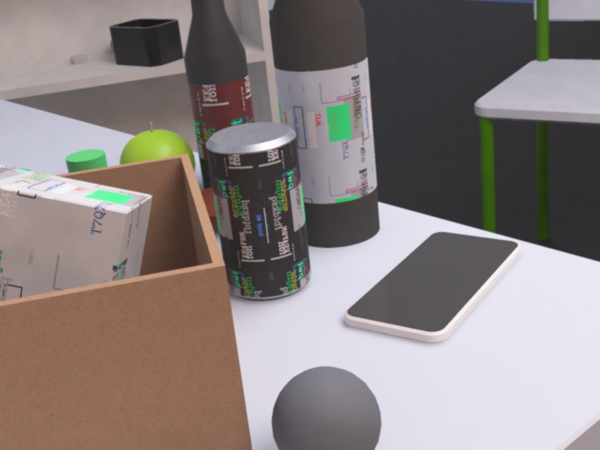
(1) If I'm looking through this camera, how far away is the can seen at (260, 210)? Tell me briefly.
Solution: That's 633 mm.
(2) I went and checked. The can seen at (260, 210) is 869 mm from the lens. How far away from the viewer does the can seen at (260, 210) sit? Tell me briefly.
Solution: It's 869 mm away.
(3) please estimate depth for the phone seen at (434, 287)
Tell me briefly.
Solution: The depth is 878 mm.
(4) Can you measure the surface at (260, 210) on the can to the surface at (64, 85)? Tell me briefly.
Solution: Straight line: 1594 mm.
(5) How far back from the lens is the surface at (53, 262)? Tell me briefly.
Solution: Depth: 643 mm.
